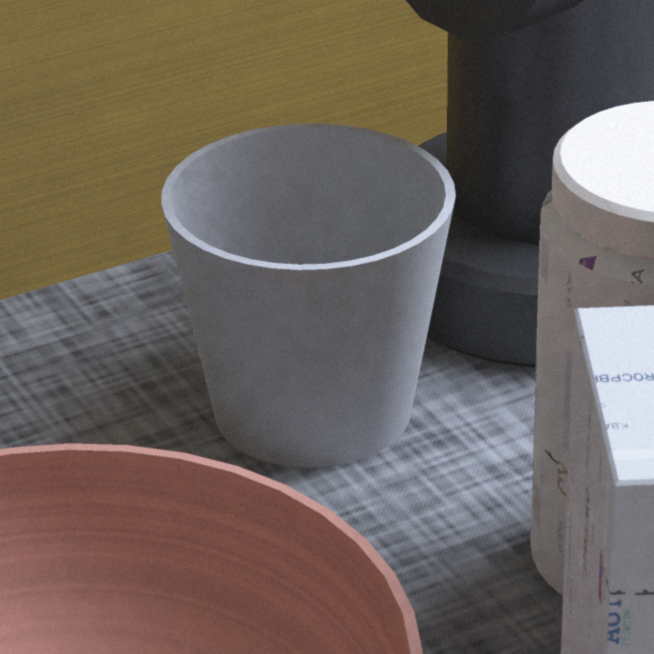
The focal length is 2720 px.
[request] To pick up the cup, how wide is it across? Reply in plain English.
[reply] For the cup, the width is 81 millimetres.
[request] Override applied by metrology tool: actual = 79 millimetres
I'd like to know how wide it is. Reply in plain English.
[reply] The span of the cup from edge to edge is 79 millimetres.
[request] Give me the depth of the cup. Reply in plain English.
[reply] The cup sits 805 millimetres from the camera.
